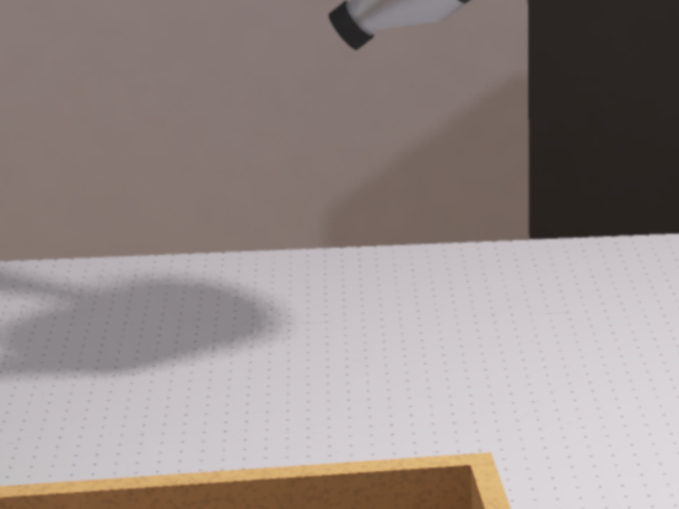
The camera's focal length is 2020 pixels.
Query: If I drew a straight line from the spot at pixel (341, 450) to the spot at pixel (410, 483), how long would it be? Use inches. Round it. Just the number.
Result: 16
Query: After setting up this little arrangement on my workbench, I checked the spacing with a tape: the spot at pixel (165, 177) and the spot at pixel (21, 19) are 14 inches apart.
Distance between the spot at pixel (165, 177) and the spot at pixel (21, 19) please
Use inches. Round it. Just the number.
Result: 14
